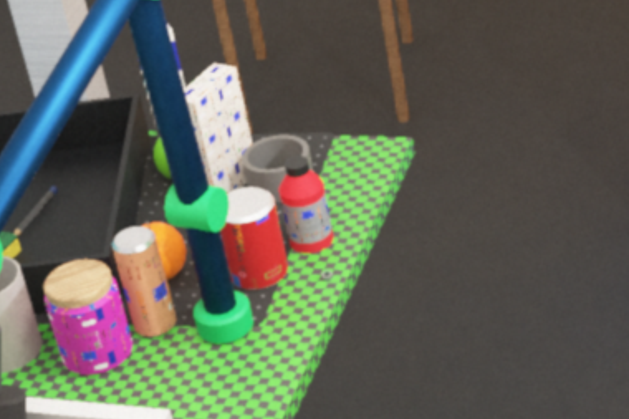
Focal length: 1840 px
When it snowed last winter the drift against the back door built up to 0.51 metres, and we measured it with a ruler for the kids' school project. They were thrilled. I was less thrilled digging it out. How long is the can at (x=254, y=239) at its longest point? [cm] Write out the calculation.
Depth ≈ 227.2 cm
Endpoints: (242, 190), (262, 289)
Size in pixels = √((262 − 242)² + (289 − 190)²) = 101 px
Actual size = depth × size in pixels / focal length = 227.2 × 101 / 1840 = 12.5 cm
